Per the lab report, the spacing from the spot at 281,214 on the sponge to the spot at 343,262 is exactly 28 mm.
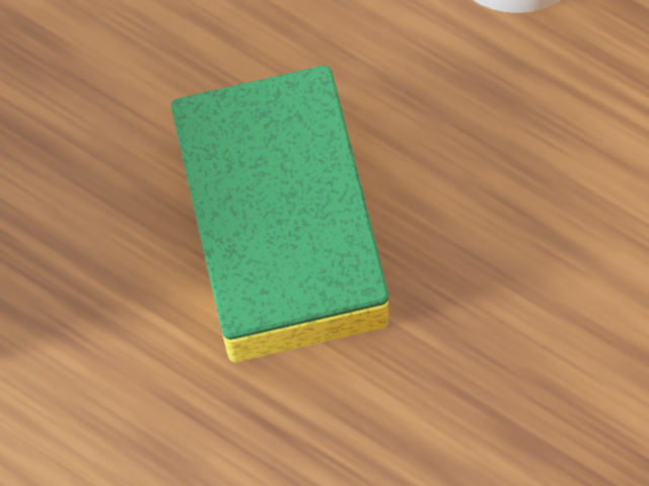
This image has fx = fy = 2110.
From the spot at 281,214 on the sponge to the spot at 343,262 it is 28 mm.
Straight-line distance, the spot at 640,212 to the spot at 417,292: 87 mm.
